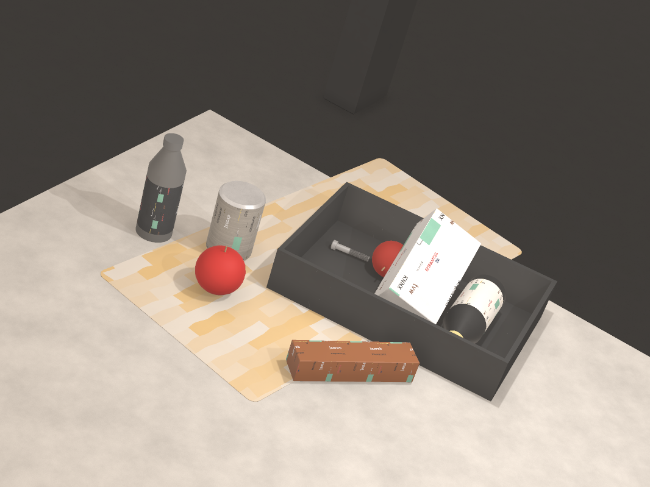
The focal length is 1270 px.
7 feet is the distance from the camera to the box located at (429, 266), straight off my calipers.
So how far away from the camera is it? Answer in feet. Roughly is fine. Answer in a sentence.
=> It's 7 feet, as stated.
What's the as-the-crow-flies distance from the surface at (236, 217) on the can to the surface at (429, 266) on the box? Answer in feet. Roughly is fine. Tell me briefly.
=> Straight line: 1 foot.
